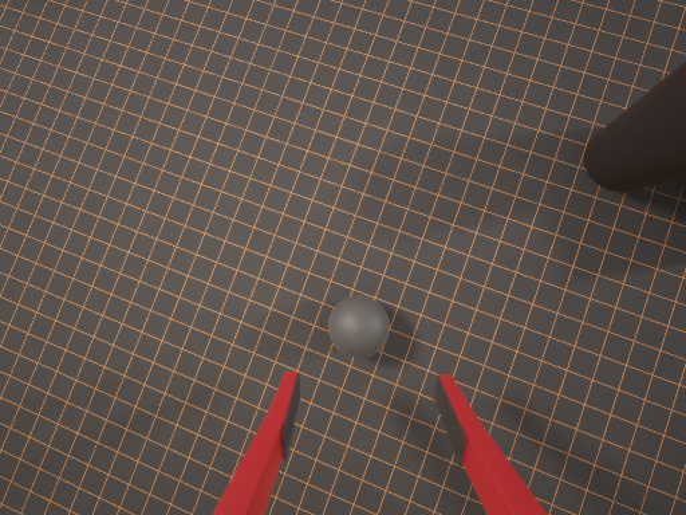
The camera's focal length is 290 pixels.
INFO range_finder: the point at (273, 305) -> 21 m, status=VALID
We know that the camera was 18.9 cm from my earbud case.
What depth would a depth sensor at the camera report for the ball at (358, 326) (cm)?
It's 16.8 cm away.
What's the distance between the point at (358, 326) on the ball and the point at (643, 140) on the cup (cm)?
They're about 18.8 cm apart.
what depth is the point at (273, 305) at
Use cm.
I think there's been a mix-up: it looks like 21.2 cm, not 21 m.
